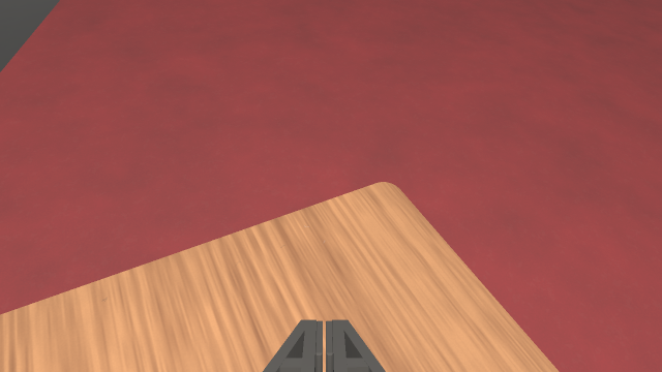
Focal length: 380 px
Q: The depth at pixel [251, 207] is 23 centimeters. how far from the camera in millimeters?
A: 230 mm
